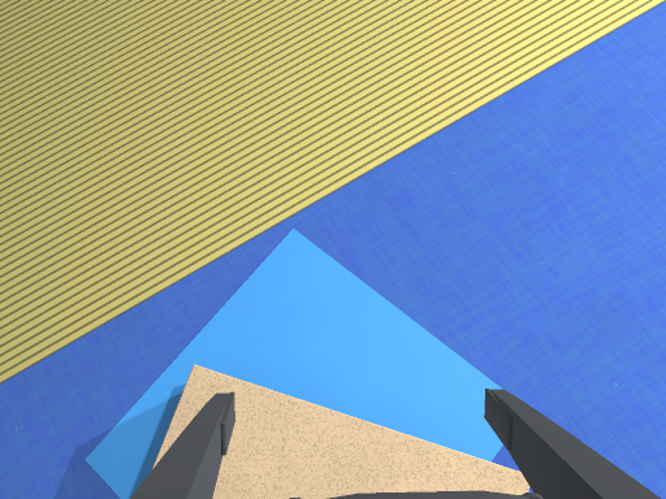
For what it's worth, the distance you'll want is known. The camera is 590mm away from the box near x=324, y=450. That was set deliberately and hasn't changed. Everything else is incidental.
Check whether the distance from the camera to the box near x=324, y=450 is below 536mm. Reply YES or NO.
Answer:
NO.
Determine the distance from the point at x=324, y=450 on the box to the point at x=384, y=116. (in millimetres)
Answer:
Straight line: 1501mm.
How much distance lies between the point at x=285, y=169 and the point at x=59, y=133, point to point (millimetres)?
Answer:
817mm
